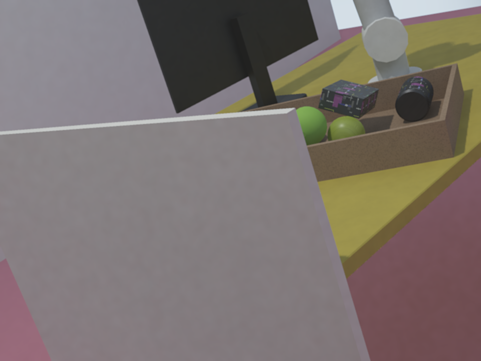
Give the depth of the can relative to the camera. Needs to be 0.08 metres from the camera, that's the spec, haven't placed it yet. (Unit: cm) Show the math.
True span ≈ 7.1 cm
Endpoints: (398, 93), (430, 104)
Apparent span = √((430 − 398)² + (104 − 93)²) = 34 px
Focal length ≈ 780 px
Distance = focal length × true span ÷ apparent span = 780 × 7.1 ÷ 34 = 162.9 cm
